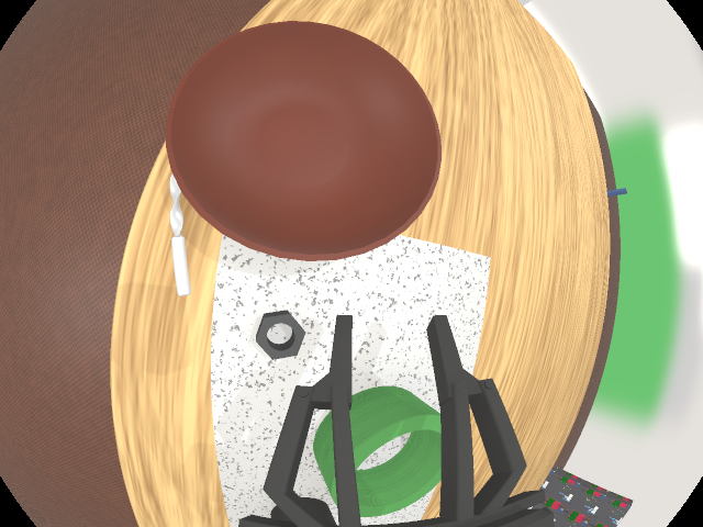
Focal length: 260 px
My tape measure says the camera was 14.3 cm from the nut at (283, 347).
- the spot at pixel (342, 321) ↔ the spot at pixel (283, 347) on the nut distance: 4.5 cm
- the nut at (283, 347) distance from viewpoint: 14.3 cm
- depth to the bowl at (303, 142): 15.2 cm
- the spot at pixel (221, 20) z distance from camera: 63.8 cm
